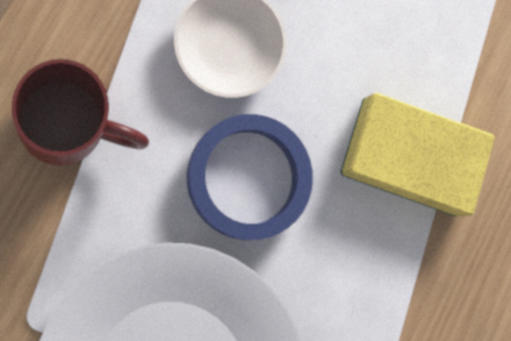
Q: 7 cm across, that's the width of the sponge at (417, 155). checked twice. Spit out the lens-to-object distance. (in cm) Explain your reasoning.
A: Real span ≈ 7.0 cm (given)
Edges: (403, 197), (433, 113)
Apparent span = √((433 − 403)² + (197 − 113)²) = 89 px
Focal length ≈ 1070 px
Distance from the camera = focal length × real span ÷ apparent span = 1070 × 7.0 ÷ 89 = 84.2 cm
